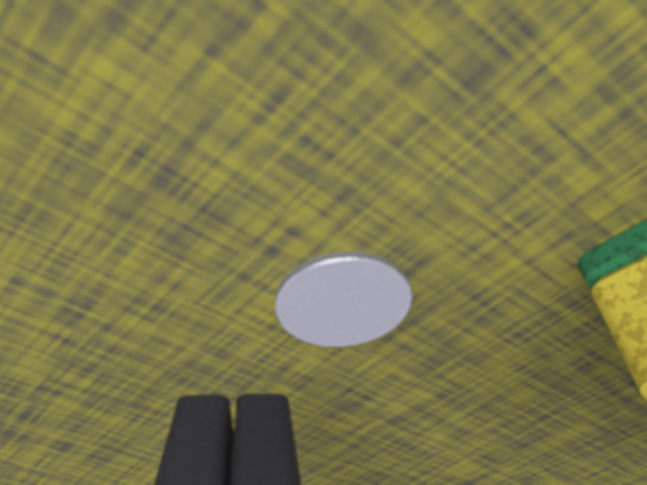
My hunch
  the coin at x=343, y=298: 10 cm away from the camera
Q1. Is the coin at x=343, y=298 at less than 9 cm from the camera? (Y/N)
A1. N

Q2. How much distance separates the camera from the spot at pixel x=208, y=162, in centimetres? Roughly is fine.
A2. That's 10 cm.

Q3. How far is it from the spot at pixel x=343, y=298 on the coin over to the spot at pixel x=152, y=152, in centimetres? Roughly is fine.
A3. Roughly 4 cm.

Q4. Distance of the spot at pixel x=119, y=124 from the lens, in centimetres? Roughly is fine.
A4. Around 9 cm.

